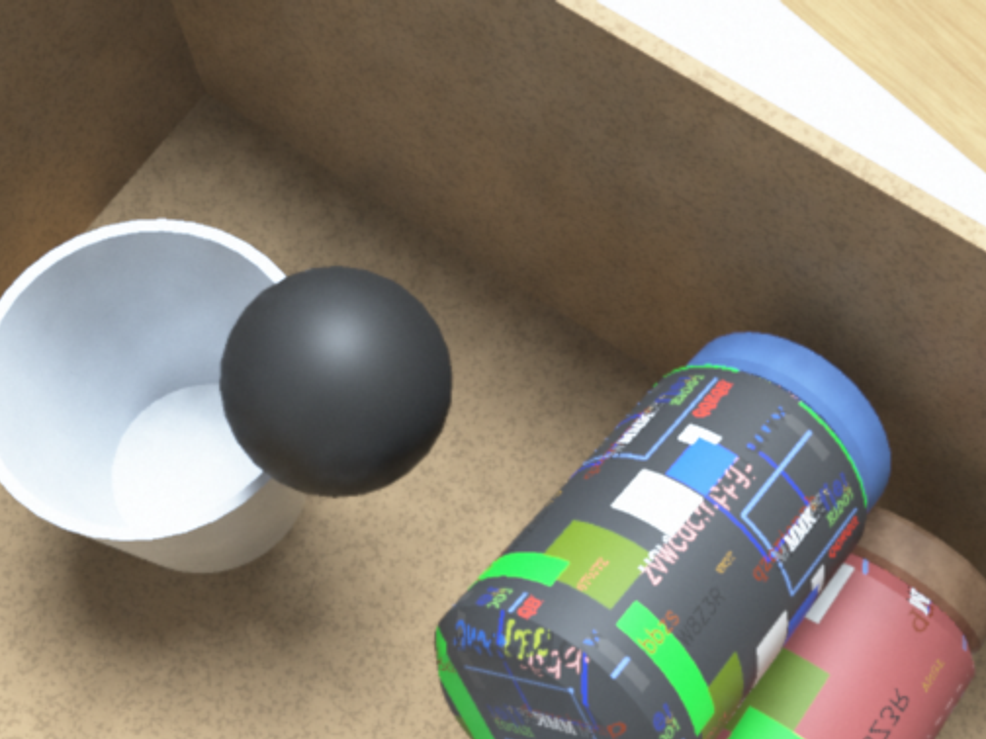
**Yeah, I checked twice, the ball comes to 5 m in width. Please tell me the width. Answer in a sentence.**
Roughly 5 centimeters. The 5 m figure must have the wrong number or unit.

